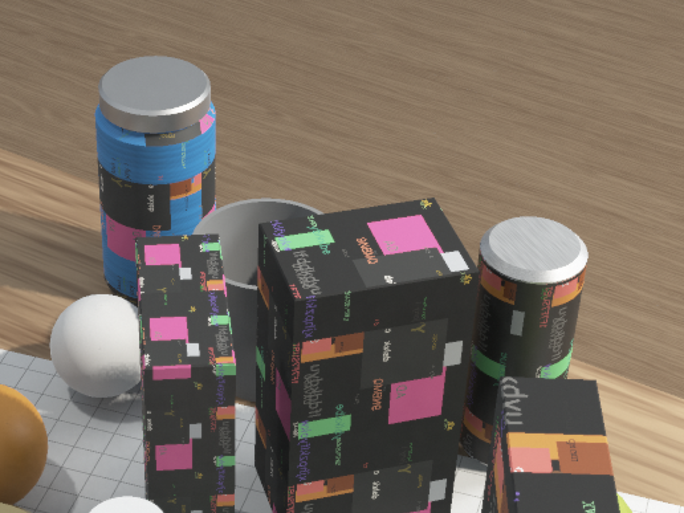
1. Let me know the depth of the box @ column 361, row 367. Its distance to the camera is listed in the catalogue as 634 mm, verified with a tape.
634 mm.
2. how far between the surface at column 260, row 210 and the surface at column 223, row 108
1177 mm.
